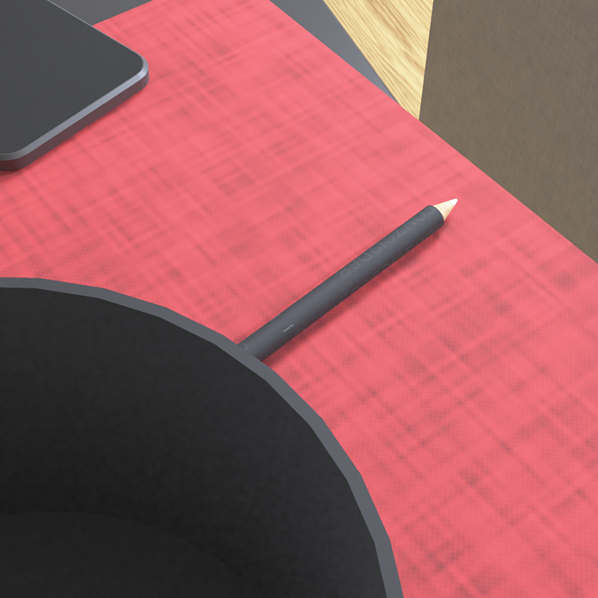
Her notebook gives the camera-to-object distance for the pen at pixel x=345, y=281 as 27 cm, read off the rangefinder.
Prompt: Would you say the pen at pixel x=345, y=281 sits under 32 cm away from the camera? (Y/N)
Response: Y

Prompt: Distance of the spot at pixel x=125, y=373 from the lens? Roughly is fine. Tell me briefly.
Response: The range from the camera to the spot at pixel x=125, y=373 is 20 cm.

